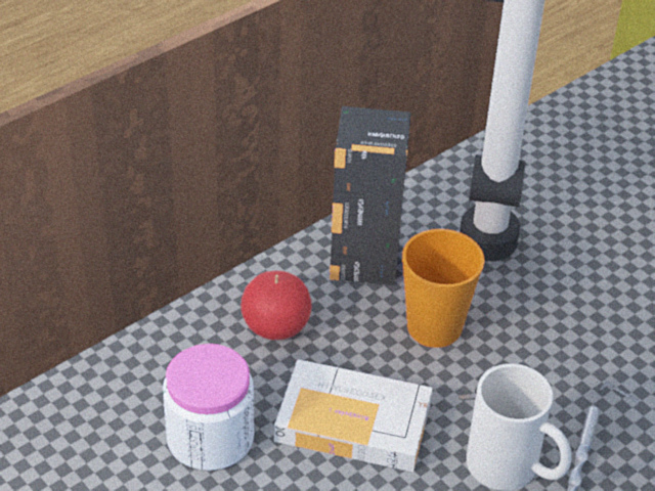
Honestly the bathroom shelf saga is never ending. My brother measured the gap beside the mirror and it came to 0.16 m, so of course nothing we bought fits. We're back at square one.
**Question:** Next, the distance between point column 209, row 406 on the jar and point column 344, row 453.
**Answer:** Just about 0.16 m.

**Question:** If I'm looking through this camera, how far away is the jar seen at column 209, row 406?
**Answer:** 1.38 m or so.

